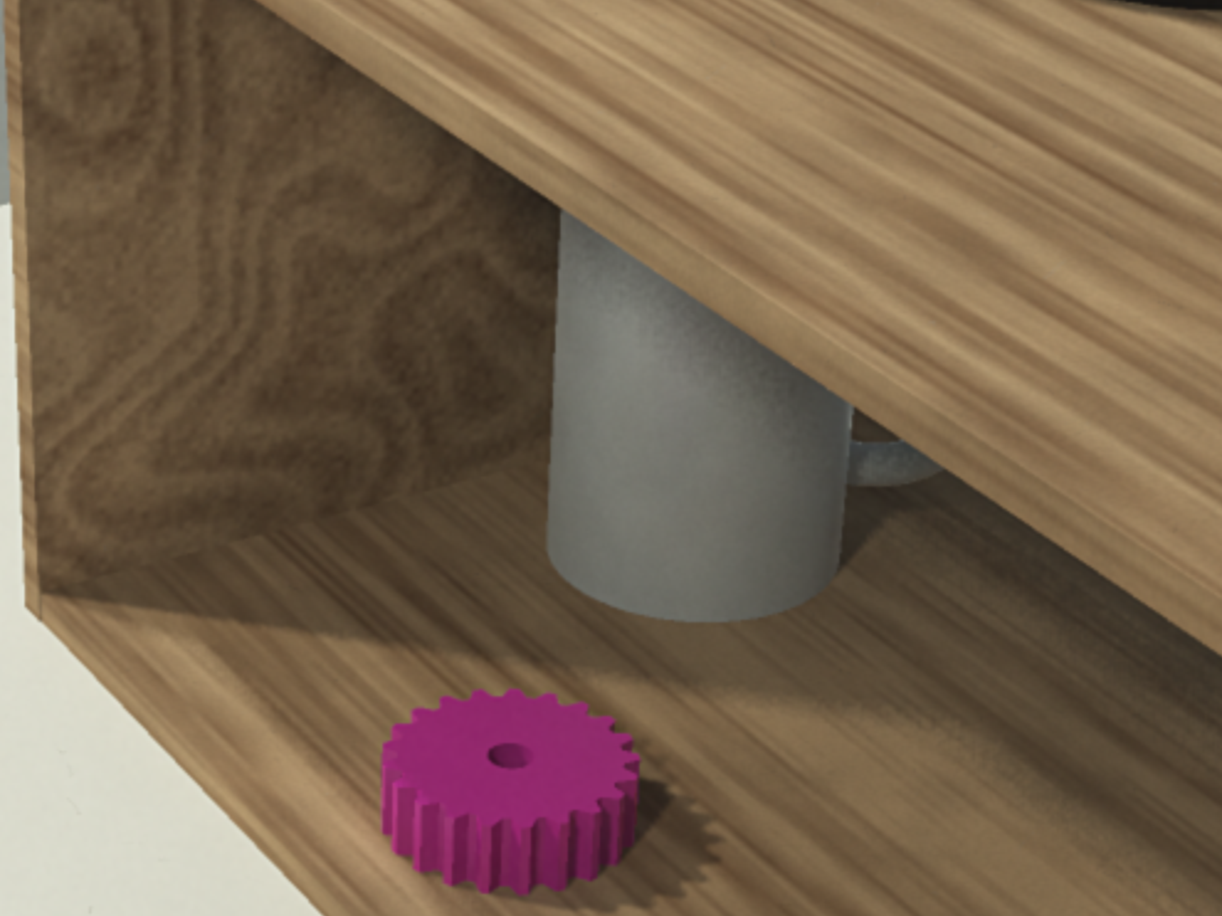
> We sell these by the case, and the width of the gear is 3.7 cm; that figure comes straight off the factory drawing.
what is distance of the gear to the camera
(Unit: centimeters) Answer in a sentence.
The depth is 54.3 cm.
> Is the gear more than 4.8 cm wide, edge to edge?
no
